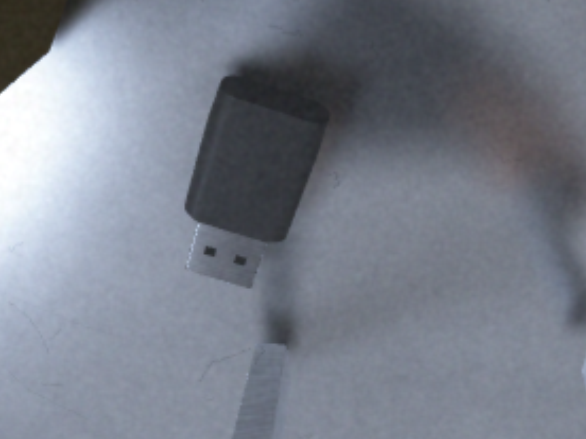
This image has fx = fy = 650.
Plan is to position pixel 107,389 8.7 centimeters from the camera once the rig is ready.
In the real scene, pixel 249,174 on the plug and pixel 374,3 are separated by 3.2 centimeters, point to point.
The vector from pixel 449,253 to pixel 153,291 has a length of 5.6 centimeters.
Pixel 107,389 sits 14.2 centimeters from the camera.
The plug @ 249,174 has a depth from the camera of 9.7 centimeters.
